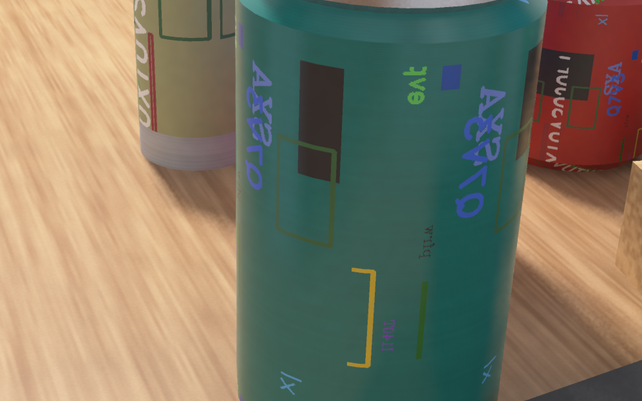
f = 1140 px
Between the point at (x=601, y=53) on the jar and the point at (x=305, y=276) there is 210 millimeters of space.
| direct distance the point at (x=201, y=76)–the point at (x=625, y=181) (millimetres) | 172 |
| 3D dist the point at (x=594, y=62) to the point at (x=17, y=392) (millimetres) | 244 |
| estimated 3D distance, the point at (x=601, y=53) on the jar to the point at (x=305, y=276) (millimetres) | 210 |
